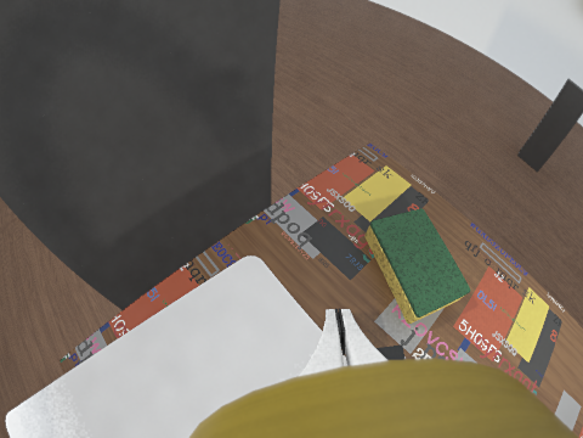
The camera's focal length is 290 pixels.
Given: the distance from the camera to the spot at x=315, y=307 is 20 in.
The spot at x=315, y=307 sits 20 in from the camera.
